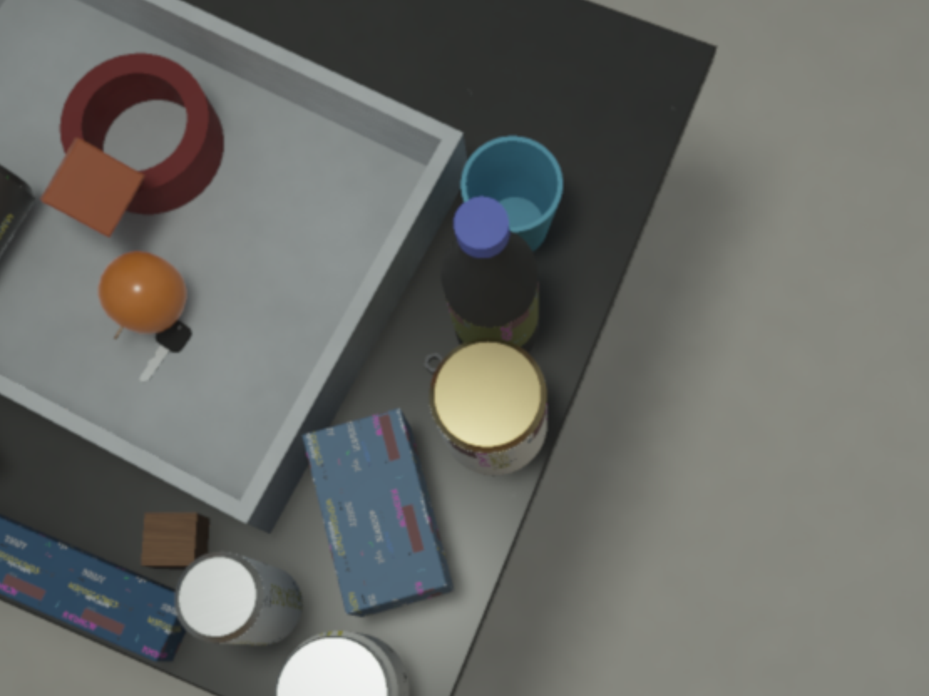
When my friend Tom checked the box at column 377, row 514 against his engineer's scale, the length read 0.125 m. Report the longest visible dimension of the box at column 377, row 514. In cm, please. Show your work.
Physical span ≈ 12.5 cm, as given
So the length is 12.5 cm.
